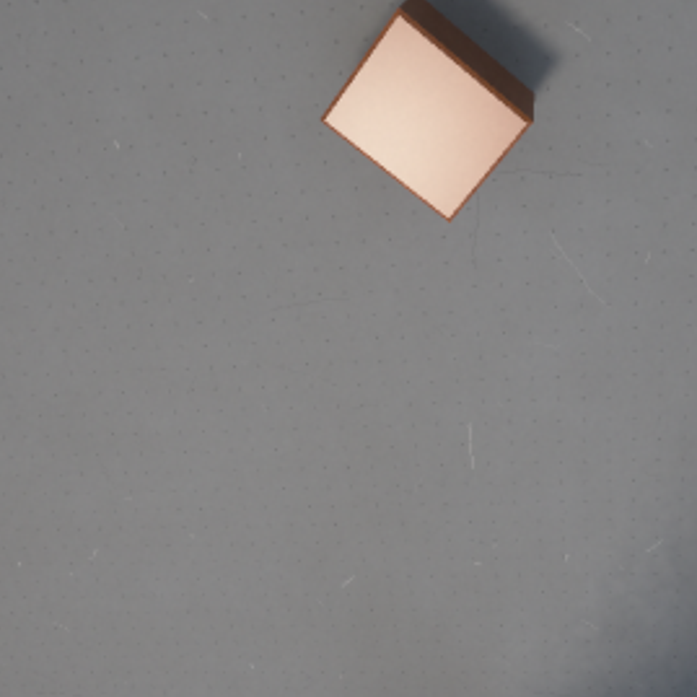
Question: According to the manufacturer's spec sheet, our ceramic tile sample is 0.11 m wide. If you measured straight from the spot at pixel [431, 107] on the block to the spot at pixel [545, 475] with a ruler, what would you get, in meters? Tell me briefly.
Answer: Somewhere around 0.171 m.

